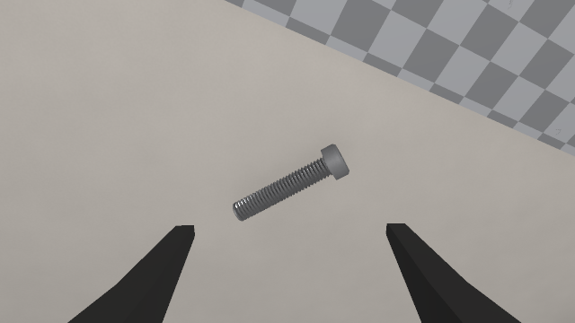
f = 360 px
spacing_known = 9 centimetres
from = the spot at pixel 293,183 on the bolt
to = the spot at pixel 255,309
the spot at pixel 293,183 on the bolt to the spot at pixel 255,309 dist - 9 centimetres
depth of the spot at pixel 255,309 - 19 centimetres
